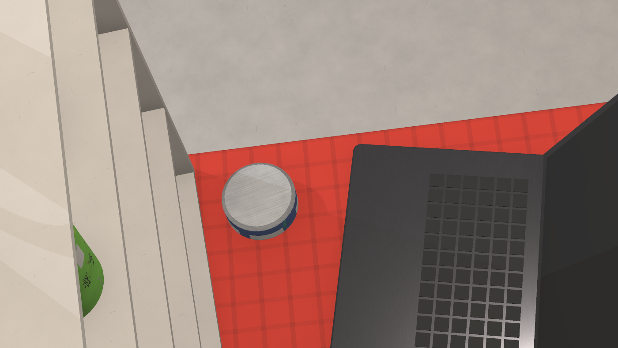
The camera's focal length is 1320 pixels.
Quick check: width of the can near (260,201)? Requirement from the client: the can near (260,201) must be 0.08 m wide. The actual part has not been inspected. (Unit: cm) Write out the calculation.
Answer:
Depth ≈ 149.6 cm
Edge pixels: (224, 212), (295, 190)
Size in the image = √((295 − 224)² + (212 − 190)²) = 74 px
Real size = depth × size in the image ÷ focal length = 149.6 × 74 ÷ 1320 = 8.4 cm
